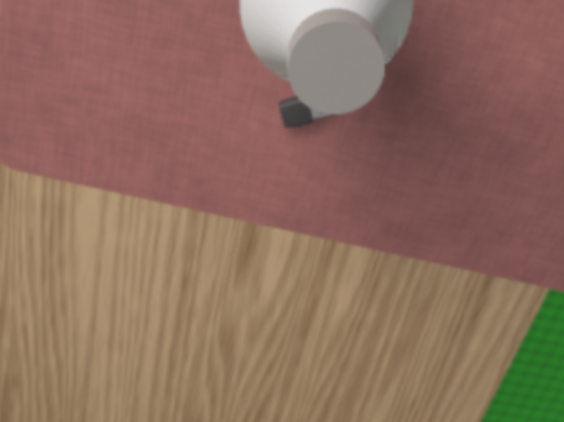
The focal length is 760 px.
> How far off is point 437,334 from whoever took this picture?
56.1 centimetres
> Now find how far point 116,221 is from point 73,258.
4.5 centimetres
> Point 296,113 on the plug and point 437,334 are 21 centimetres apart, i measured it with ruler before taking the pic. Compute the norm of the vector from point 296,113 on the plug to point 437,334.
21 centimetres
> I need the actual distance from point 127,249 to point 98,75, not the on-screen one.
12.4 centimetres
